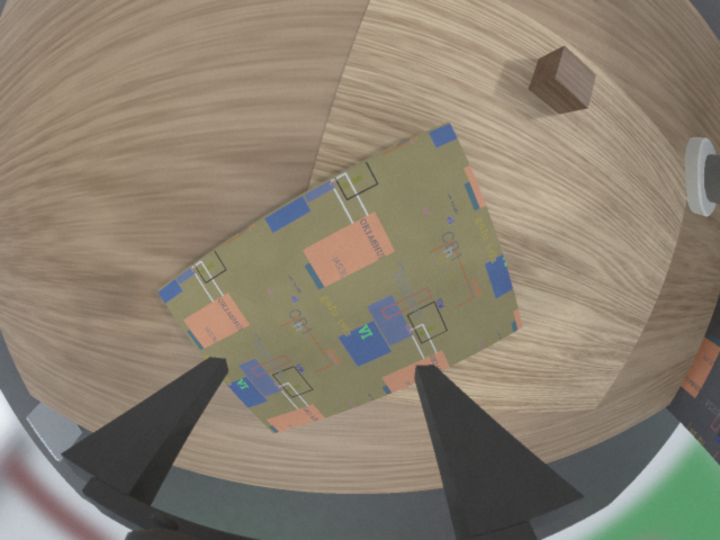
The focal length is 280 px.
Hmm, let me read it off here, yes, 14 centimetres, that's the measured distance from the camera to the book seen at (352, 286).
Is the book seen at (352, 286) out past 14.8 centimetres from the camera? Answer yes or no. No.
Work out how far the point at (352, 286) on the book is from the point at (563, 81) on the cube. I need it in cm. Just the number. 16.5
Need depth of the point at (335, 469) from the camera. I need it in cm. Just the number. 22.8
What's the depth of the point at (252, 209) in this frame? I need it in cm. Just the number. 15.2
